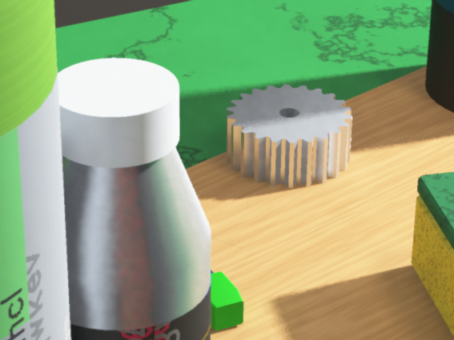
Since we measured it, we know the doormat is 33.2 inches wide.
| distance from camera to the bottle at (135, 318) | 16.1 inches |
